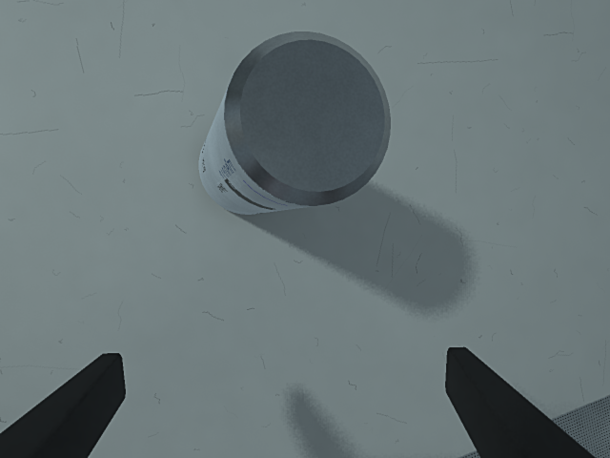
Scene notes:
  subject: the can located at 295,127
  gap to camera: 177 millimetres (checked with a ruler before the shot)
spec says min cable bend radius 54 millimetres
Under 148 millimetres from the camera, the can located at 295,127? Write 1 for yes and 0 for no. 0
